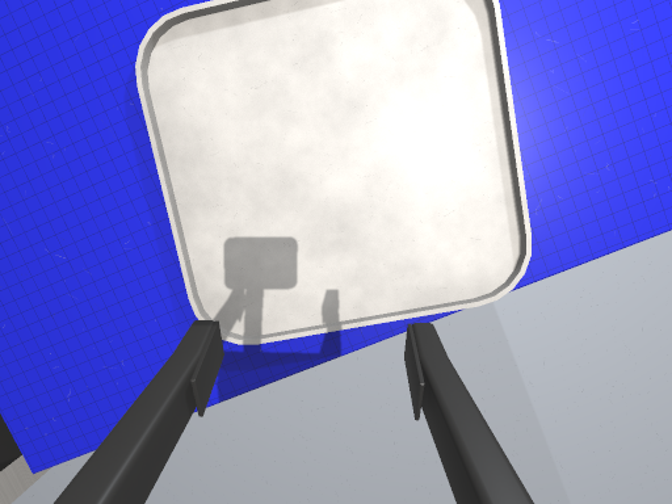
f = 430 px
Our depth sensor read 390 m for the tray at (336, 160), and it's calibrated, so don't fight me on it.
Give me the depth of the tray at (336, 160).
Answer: It looks closer to 390 millimetres, so I'd double-check that 390 m.
